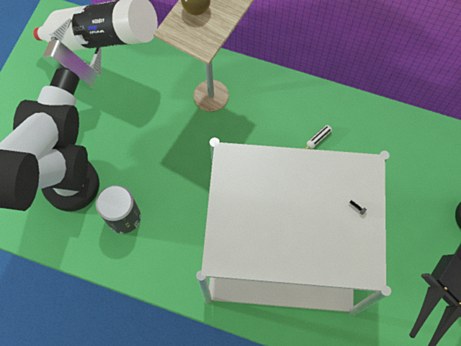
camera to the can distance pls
113 centimetres
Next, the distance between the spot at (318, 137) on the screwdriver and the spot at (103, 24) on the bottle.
52 centimetres
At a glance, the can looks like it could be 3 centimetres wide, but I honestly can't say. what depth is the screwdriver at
128 centimetres
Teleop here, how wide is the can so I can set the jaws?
7 centimetres
